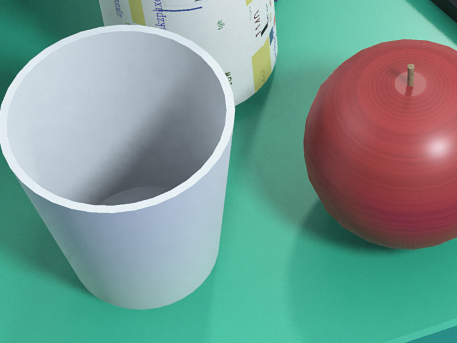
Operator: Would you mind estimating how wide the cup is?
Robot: Close to 0.082 m.
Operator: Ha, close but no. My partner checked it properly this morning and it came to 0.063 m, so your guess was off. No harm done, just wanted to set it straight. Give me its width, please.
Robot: 0.063 m
